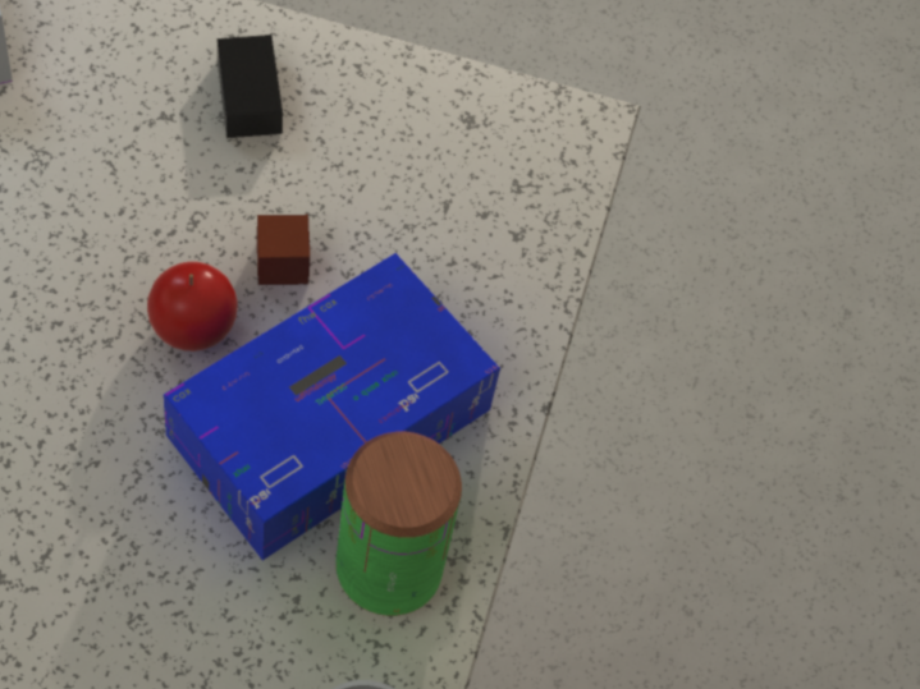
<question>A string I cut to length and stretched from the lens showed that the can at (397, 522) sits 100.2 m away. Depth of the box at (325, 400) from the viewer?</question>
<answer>111.8cm</answer>
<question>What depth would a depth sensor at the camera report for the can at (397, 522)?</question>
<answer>Roughly 100.2cm. The 100.2 m figure must have the wrong number or unit.</answer>
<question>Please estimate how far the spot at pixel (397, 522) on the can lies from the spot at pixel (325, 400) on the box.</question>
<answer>13.5cm</answer>
